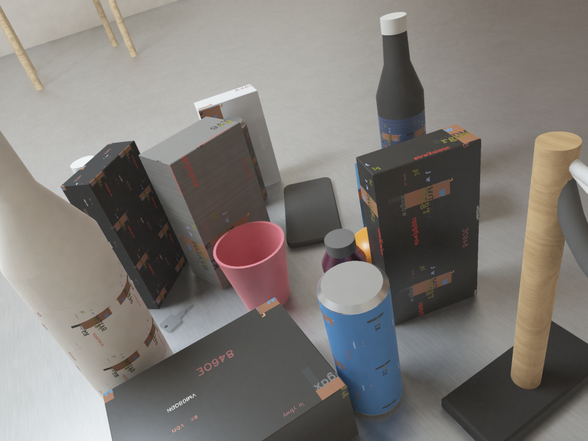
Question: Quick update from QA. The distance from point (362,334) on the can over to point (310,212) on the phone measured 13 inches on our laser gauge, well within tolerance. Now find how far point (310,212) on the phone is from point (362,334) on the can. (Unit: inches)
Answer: 13 inches

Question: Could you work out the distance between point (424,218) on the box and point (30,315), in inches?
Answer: 20.7 inches

